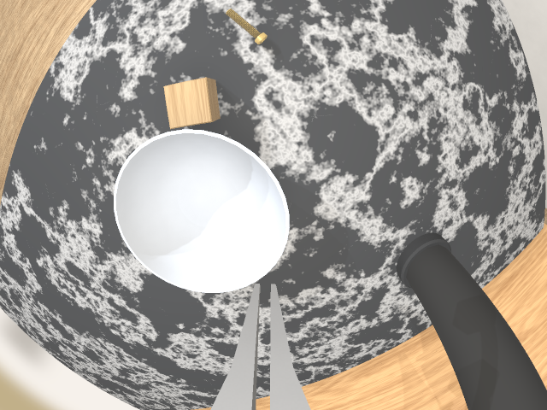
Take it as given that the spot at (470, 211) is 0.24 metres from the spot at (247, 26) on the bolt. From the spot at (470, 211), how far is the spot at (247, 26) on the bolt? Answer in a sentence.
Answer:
You said it's 0.24 metres.
